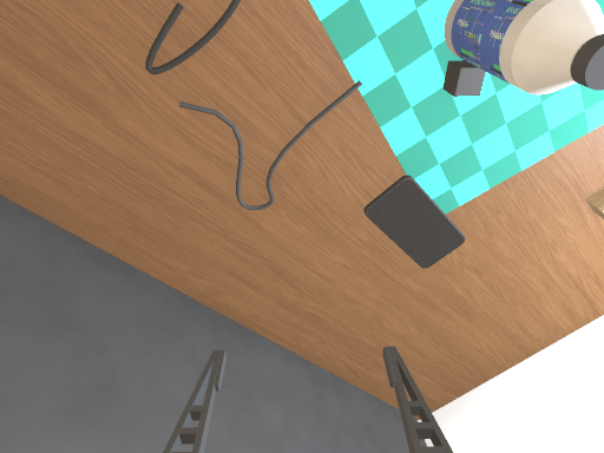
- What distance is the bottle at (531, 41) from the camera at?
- 267 mm
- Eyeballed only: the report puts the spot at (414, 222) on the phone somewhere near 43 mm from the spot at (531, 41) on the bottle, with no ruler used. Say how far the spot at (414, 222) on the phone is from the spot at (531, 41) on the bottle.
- 251 mm
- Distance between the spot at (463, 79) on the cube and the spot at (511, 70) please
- 90 mm
